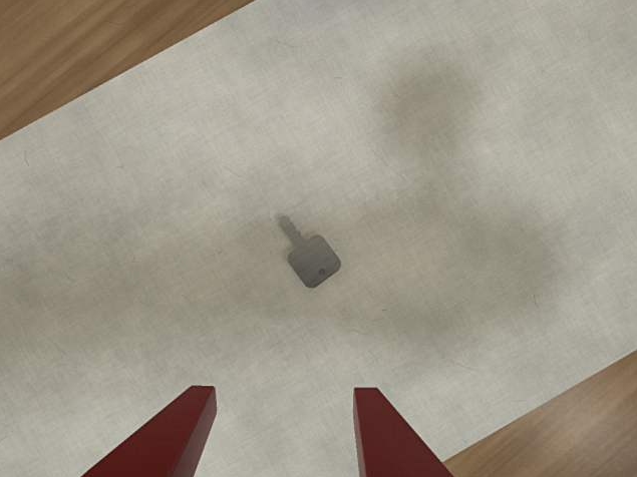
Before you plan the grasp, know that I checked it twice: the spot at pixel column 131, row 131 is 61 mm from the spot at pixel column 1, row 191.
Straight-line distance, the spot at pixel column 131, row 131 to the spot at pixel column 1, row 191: 61 mm.
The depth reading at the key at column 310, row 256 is 152 mm.
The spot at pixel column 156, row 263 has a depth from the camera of 153 mm.
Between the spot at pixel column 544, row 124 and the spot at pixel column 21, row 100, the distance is 227 mm.
